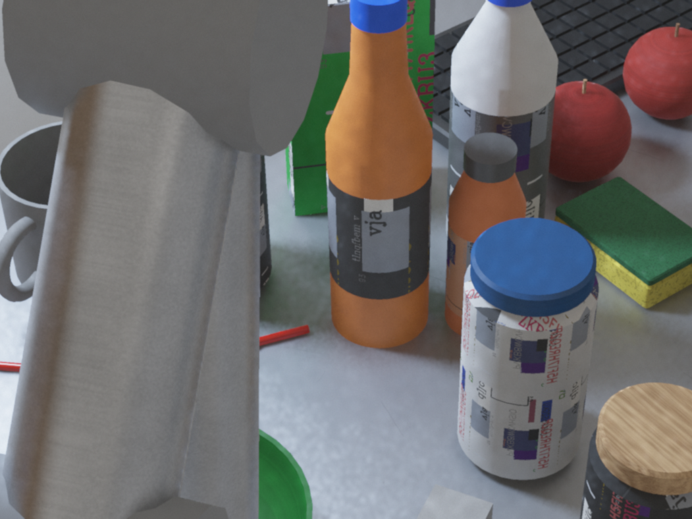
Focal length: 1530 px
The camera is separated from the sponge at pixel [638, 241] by 37.6 in.
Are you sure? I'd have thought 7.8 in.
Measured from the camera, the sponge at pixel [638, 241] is 37.6 in away.
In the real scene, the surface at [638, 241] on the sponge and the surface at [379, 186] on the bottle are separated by 7.9 in, point to point.
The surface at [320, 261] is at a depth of 38.8 in.
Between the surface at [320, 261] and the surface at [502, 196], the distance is 6.5 in.
